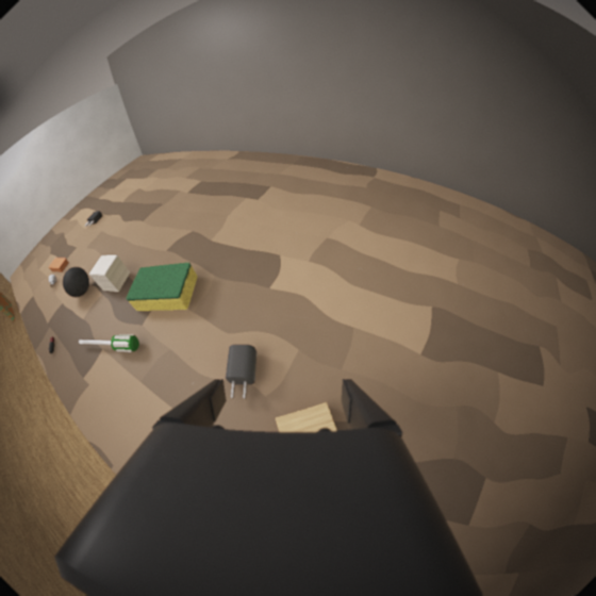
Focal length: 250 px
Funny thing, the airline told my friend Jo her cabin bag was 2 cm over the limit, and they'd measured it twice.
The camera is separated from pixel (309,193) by 46 cm.
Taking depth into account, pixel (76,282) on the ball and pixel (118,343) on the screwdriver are 18.1 cm apart.
